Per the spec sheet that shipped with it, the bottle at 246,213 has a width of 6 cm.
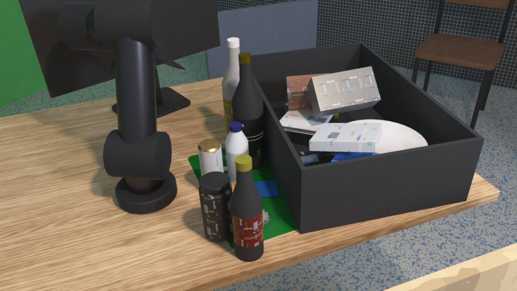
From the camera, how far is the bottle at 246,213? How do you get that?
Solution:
Actual size = 6.0 cm (from the question)
Edges: (231, 208), (262, 207)
Size in the image = sqrt((262 - 231)^2 + (208 - 207)^2) = 31 px
Focal length: about 440 px
Distance from the camera = focal length * actual size / size in the image = 440 * 6.0 / 31 = 85.2 cm
